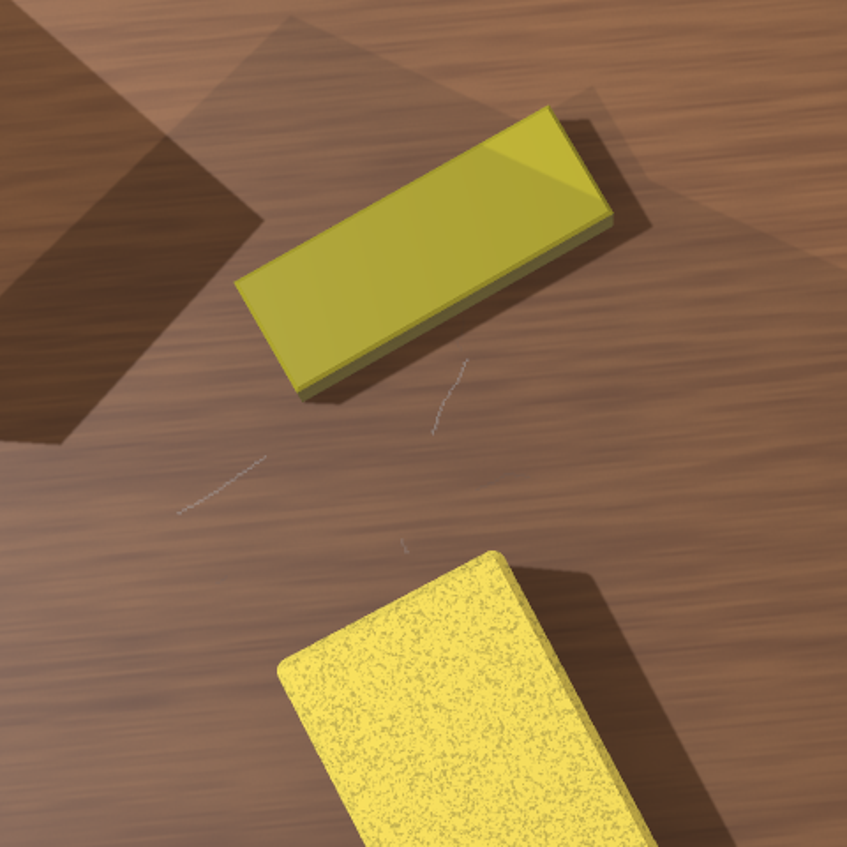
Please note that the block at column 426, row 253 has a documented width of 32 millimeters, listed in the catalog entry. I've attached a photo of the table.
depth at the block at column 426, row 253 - 662 millimeters.
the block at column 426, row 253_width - 32 millimeters.
